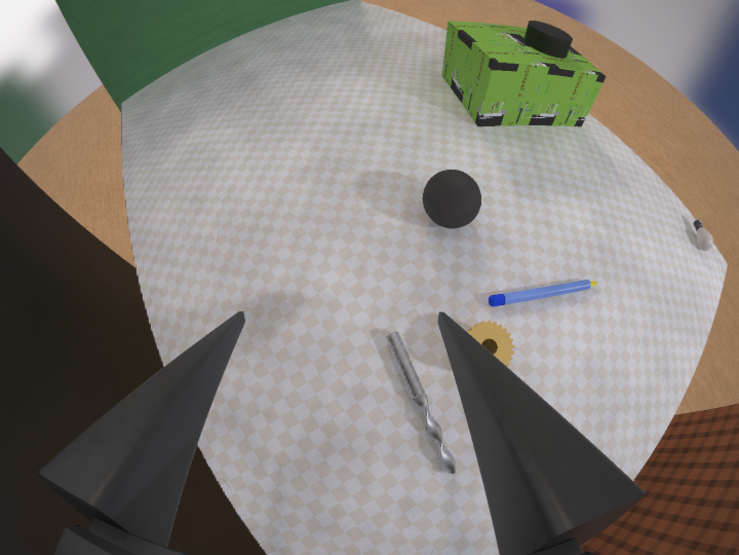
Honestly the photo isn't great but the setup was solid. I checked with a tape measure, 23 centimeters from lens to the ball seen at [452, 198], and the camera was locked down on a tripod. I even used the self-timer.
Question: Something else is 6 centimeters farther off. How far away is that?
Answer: 29 centimeters

